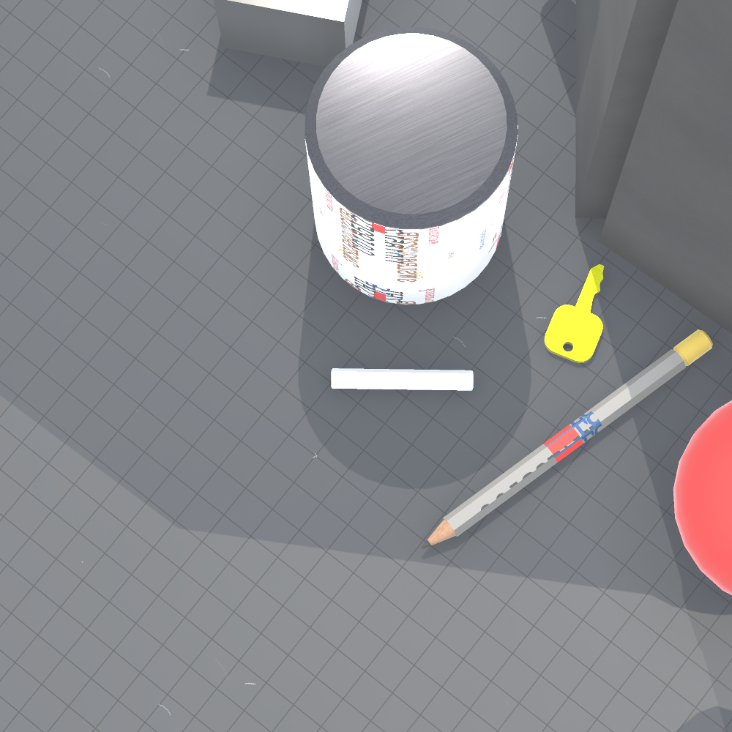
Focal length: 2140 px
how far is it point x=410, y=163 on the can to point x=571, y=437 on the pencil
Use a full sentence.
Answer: The segment joining point x=410, y=163 on the can and point x=571, y=437 on the pencil has a length of 14.1 centimeters.
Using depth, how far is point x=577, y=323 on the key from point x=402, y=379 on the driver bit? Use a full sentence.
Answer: The distance from point x=577, y=323 on the key to point x=402, y=379 on the driver bit is 7.2 centimeters.
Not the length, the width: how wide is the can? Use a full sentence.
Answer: The width of the can is 7 centimeters.
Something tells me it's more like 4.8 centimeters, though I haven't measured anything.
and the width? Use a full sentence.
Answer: The physical width of the can comes out to 7 centimeters.
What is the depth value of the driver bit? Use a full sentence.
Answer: The driver bit sits 82.3 centimeters from the camera.
